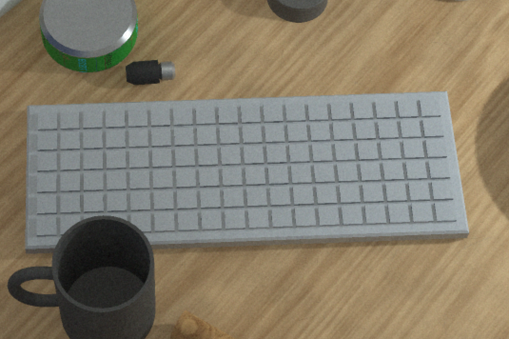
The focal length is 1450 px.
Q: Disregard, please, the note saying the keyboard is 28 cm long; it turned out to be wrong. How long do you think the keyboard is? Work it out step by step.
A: Depth ≈ 120.1 cm
Endpoints: (27, 179), (458, 164)
Size in the image = √((458 - 27)² + (179 - 164)²) = 431 px
Actual size = depth · size in the image / focal length = 120.1 · 431 / 1450 = 35.7 cm
